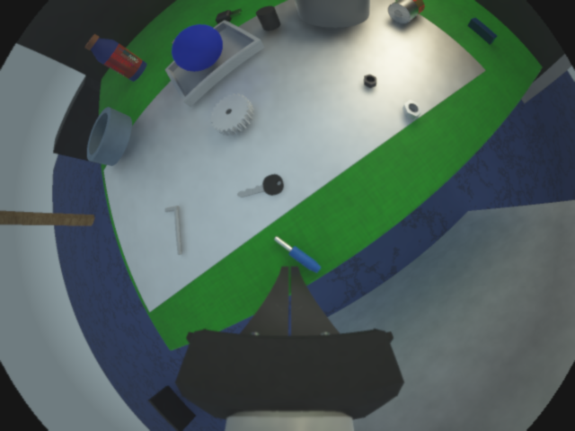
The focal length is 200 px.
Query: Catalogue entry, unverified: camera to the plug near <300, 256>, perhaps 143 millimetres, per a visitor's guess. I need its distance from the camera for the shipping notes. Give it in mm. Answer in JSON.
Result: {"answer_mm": 163}
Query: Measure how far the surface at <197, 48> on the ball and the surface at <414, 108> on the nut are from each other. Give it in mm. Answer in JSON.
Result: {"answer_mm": 239}
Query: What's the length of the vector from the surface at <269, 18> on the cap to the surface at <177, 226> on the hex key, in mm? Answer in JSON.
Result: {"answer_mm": 283}
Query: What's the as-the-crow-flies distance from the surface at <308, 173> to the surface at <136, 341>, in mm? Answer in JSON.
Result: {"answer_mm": 2157}
